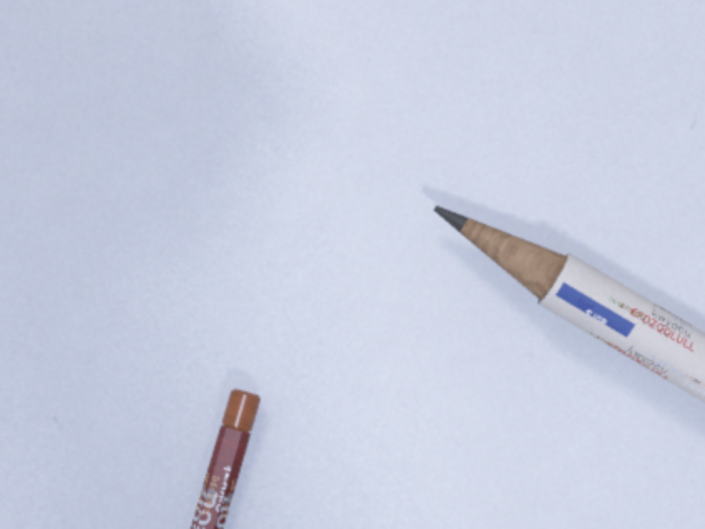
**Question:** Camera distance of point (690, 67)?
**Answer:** 30.5 centimetres

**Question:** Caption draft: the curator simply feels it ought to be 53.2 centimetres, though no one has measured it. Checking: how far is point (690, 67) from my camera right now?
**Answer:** 30.5 centimetres

